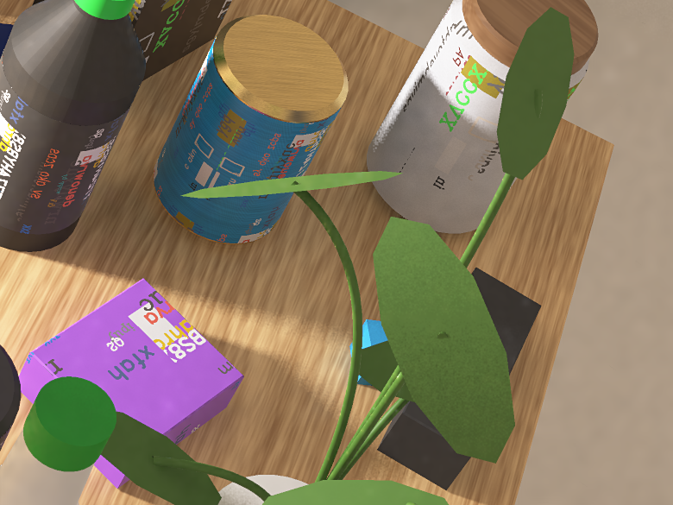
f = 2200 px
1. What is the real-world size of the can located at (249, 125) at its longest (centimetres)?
12.6 centimetres
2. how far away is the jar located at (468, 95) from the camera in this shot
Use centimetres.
117.5 centimetres
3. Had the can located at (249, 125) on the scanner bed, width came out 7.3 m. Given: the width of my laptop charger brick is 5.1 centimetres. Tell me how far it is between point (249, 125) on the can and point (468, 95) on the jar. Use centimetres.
12.9 centimetres
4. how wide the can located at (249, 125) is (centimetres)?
Roughly 7.3 centimetres. The 7.3 m figure must have the wrong number or unit.
